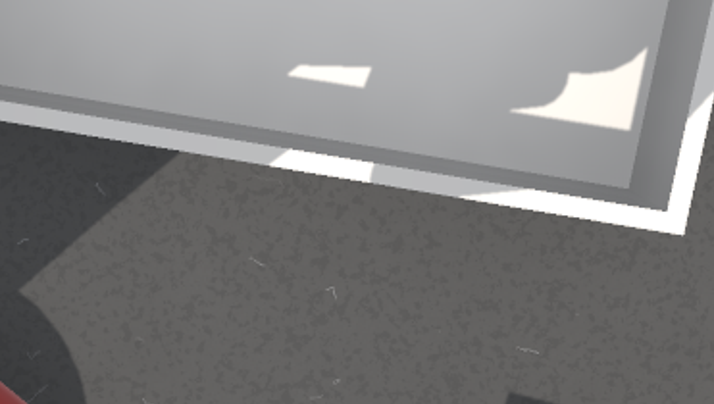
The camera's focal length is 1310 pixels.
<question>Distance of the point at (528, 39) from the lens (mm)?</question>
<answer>259 millimetres</answer>
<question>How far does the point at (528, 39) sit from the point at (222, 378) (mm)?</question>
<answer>92 millimetres</answer>
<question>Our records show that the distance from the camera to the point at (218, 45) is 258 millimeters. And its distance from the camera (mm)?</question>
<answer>258 millimetres</answer>
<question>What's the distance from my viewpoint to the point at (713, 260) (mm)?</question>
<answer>268 millimetres</answer>
